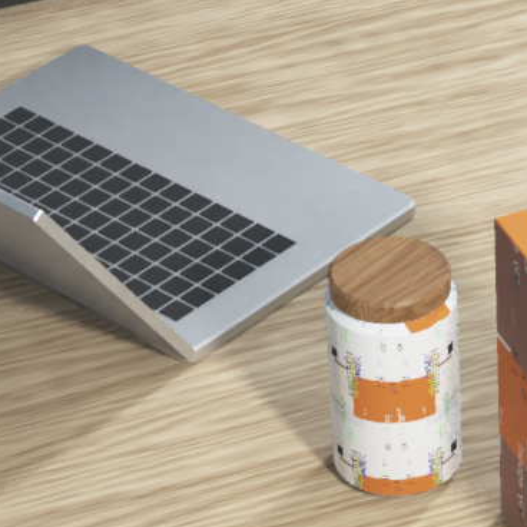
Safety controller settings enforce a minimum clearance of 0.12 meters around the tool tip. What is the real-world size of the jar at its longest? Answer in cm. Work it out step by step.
Distance: about 199.4 cm
Edges: (388, 236), (397, 495)
Span in pixels = sqrt((397 - 388)^2 + (495 - 236)^2) = 259 px
Focal length: about 3390 px
True span = distance * span in pixels / focal length = 199.4 * 259 / 3390 = 15.2 cm
